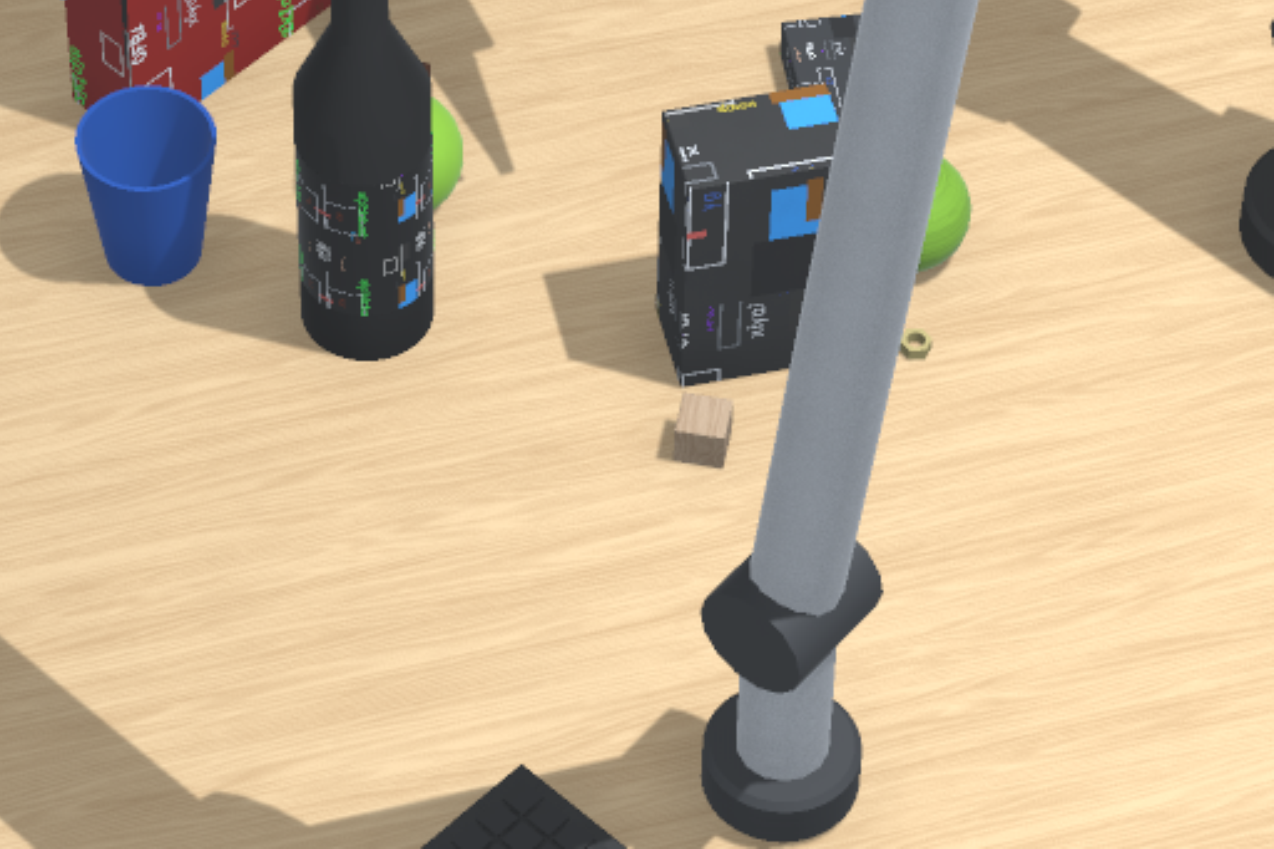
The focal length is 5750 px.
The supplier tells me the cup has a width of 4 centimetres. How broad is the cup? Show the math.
Physical size ≈ 4.0 cm (your figure)
There's nothing to calculate: the width is 4.0 cm.
